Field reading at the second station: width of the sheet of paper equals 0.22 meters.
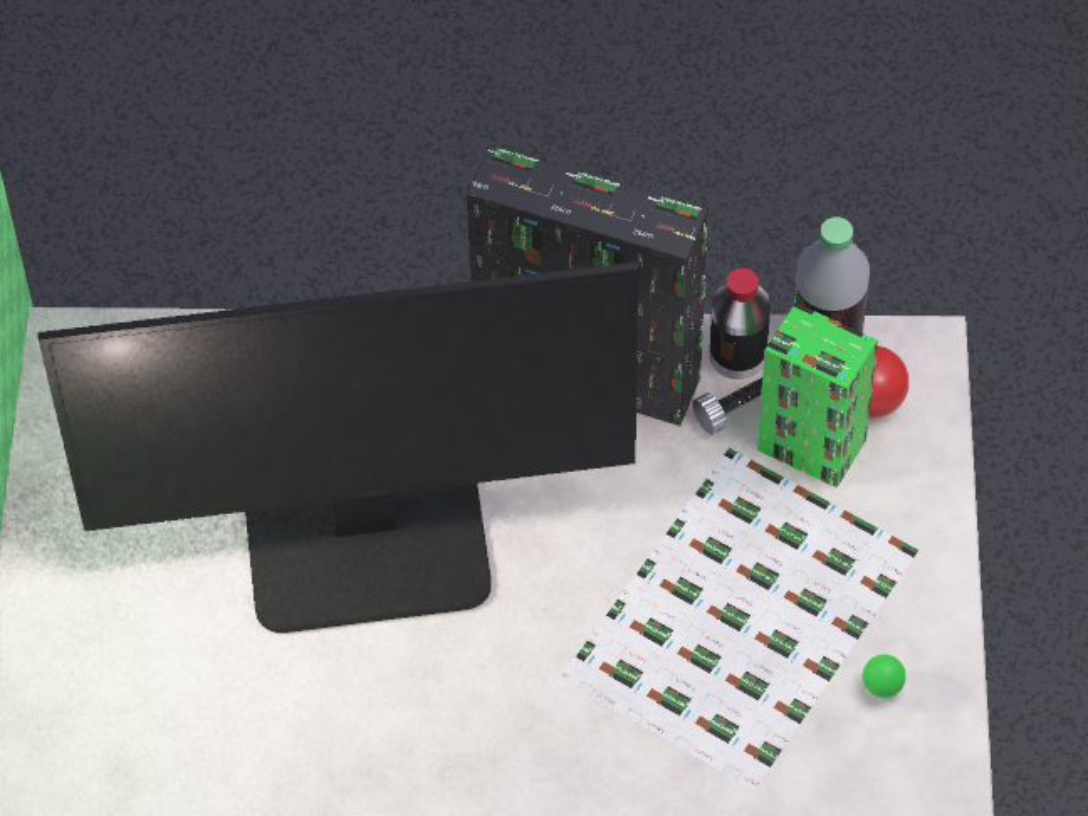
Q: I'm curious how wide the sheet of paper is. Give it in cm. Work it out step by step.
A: True span = 22.0 cm, as given
There's nothing to calculate: the width is 22.0 cm.
